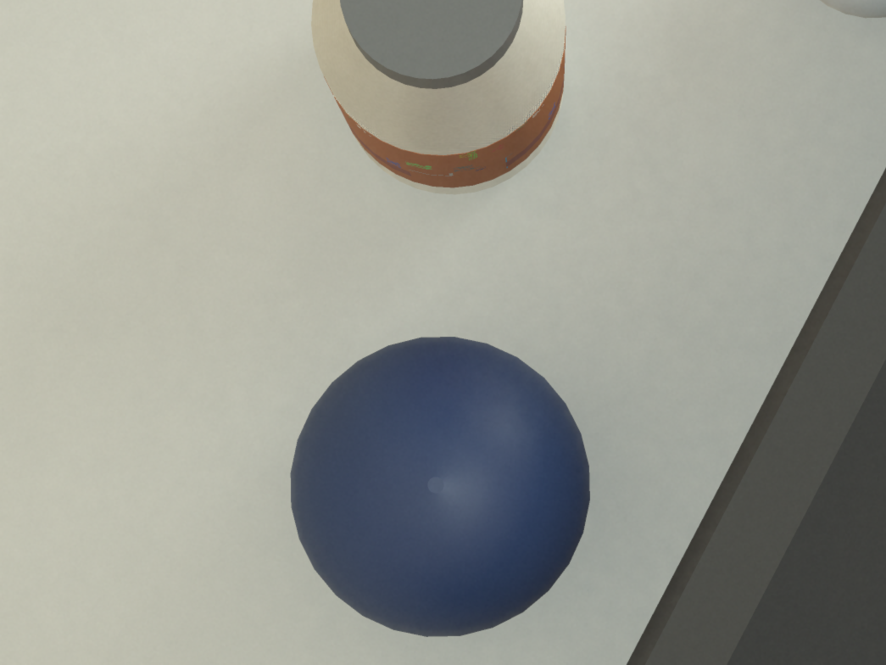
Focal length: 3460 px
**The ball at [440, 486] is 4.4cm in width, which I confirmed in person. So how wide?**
According to the information above, 4.4cm.

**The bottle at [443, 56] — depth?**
That's 44.5cm.

